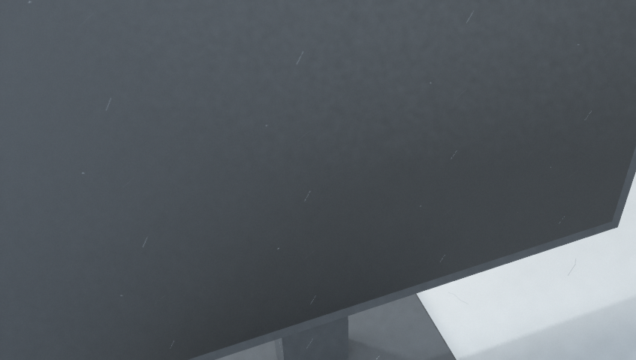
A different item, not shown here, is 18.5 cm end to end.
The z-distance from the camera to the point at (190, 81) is 41.8 cm.
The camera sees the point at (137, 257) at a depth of 48.5 cm.
